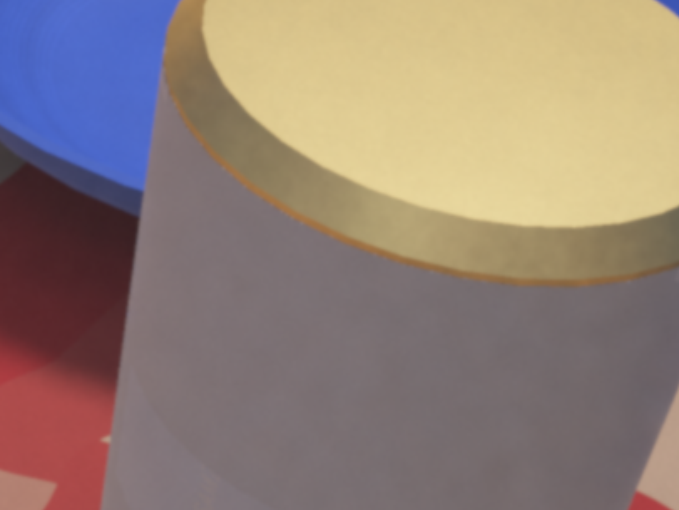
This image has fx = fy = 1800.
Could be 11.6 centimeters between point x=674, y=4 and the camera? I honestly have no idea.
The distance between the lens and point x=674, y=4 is 41.2 centimeters.
